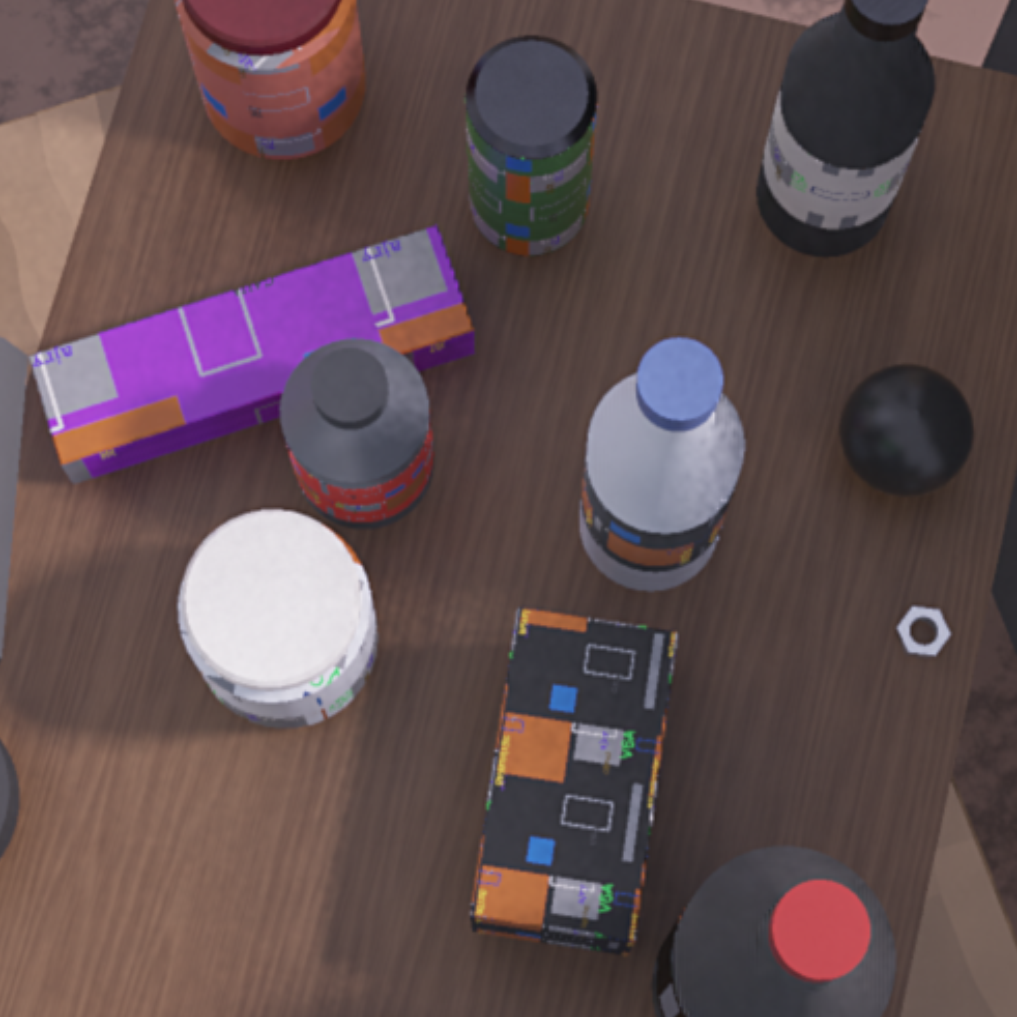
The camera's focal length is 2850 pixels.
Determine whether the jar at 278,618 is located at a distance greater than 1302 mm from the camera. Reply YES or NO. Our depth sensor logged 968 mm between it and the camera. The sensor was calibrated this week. NO
